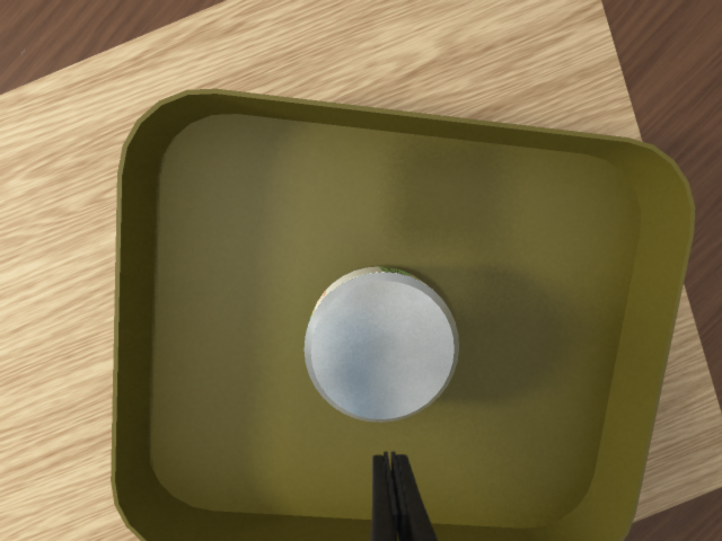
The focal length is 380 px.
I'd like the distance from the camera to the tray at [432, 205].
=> 8.9 inches from the camera.
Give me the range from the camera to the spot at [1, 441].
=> Close to 9.3 inches.
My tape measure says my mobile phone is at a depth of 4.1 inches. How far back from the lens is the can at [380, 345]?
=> The camera is 7.9 inches from the can at [380, 345].
